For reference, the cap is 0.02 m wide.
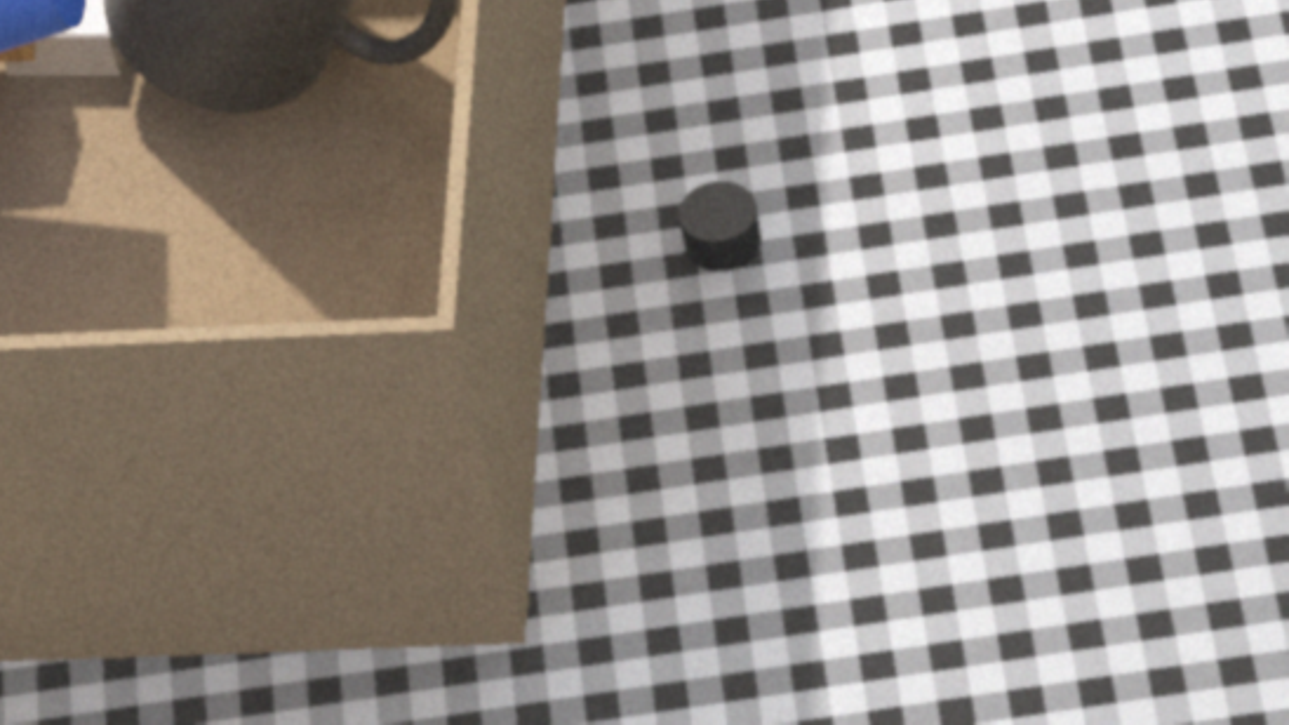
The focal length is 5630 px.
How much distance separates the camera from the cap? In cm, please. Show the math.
Physical span ≈ 2.0 cm (from the question)
Edges: (684, 232), (758, 220)
Span in pixels = √((758 - 684)² + (232 - 220)²) = 75 px
Depth = focal length · physical span / span in pixels = 5630 · 2.0 / 75 = 150.1 cm
